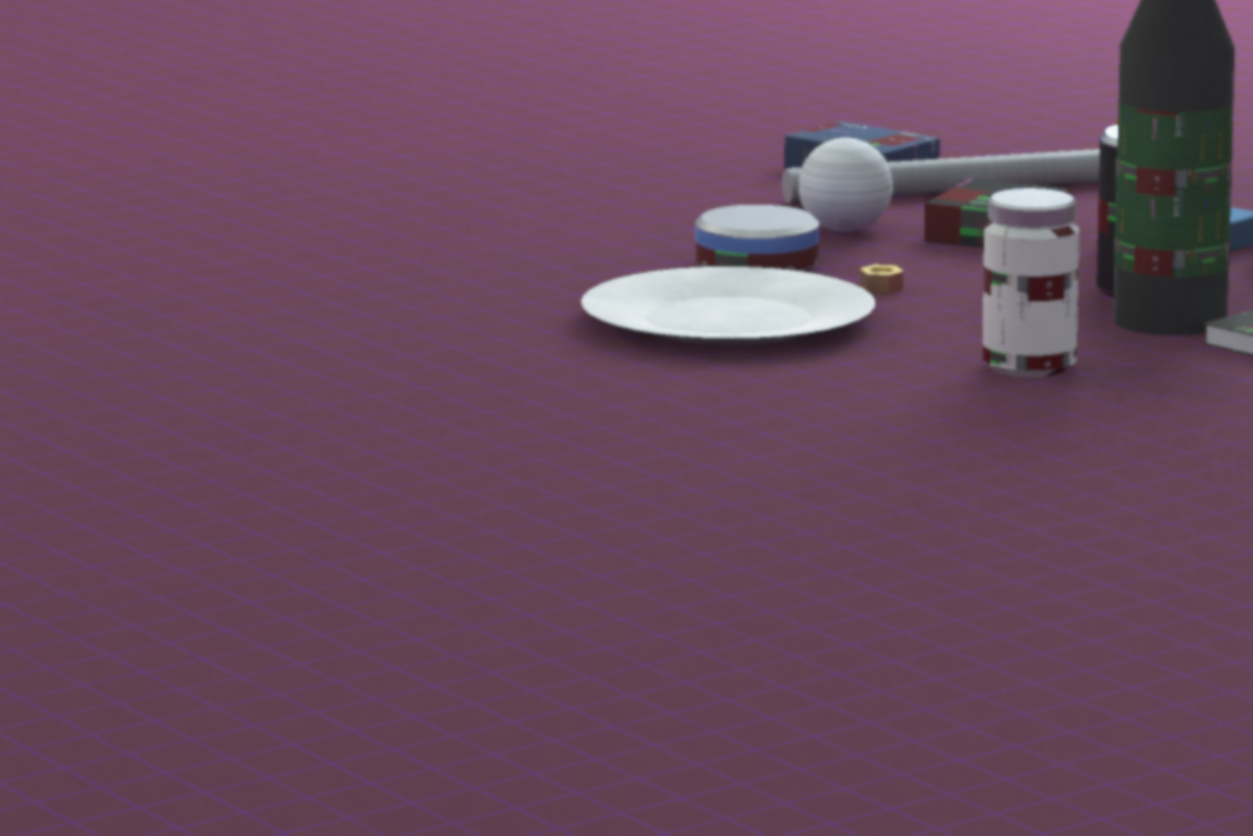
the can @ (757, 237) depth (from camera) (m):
3.55
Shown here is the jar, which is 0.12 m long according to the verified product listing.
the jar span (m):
0.12
